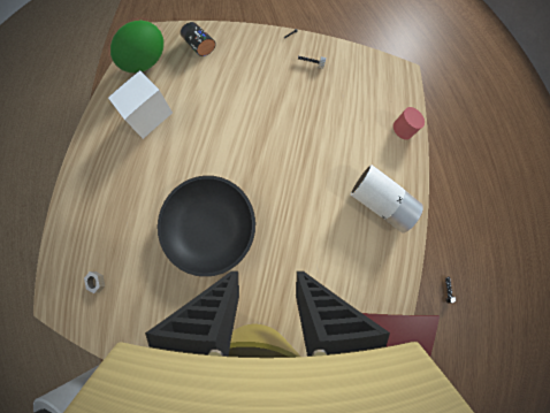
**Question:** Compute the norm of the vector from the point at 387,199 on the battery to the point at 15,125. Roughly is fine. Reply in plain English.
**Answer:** ~2.39 m

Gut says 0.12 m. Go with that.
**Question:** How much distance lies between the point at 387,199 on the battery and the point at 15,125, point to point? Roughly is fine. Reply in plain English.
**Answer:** Estimated: 2.39 m.

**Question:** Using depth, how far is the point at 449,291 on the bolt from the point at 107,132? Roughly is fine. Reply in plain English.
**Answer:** Approximately 0.41 m.

